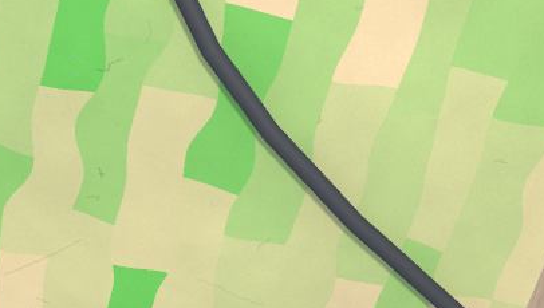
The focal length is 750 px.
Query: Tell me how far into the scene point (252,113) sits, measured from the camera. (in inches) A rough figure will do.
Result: 9 in
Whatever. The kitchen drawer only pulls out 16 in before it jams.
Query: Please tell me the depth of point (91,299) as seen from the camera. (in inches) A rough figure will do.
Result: 10 in
